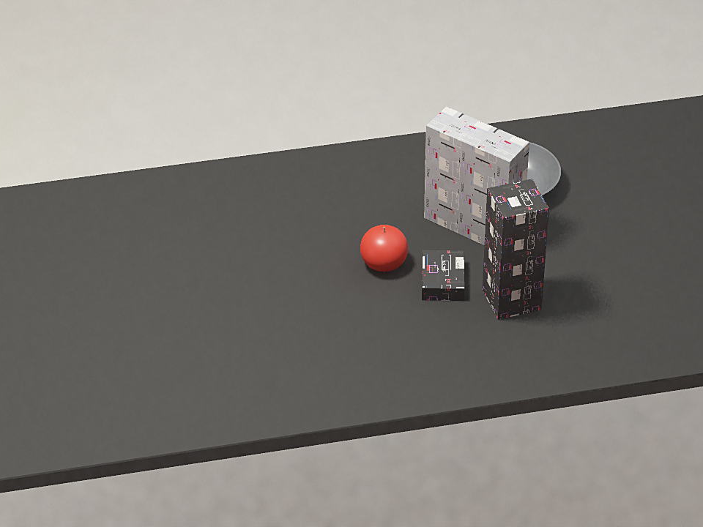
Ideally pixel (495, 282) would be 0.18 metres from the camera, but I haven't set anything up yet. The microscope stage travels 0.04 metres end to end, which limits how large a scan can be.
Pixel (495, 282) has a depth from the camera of 3.2 metres.
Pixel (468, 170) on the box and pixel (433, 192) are 0.1 metres apart.
